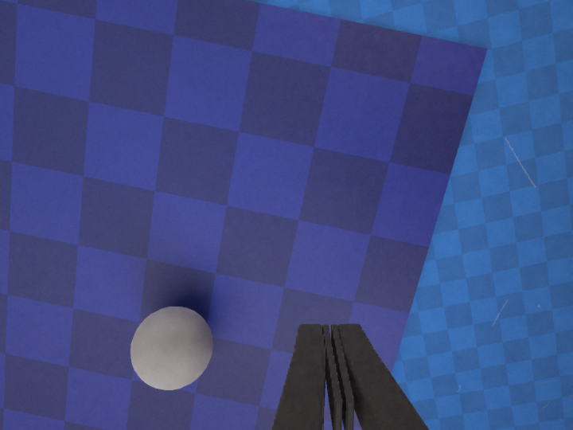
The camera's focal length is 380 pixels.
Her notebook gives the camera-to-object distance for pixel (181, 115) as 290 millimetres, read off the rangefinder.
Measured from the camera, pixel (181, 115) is 290 millimetres away.
